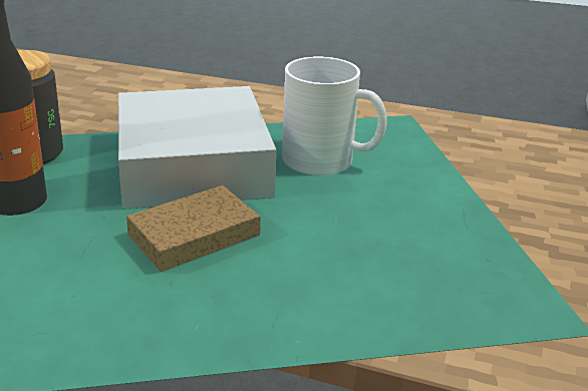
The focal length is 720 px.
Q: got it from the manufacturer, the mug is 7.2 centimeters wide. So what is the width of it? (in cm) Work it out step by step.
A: Real size ≈ 7.2 cm (from the question)
Answer: 7.2 cm
